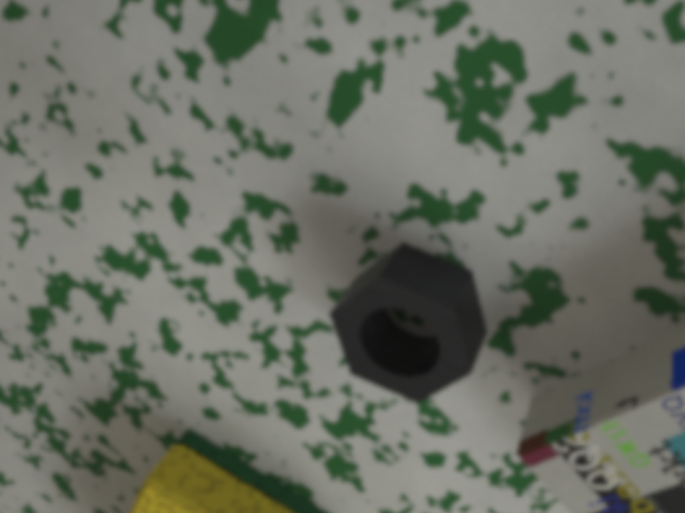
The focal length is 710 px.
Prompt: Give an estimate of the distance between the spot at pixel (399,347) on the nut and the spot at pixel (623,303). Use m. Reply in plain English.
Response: It's about 0.057 meters.

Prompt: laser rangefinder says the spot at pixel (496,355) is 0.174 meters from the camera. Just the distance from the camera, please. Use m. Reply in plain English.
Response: No need to estimate: it's 0.174 meters.

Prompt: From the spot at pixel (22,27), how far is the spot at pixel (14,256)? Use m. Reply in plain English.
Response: Straight line: 0.073 meters.

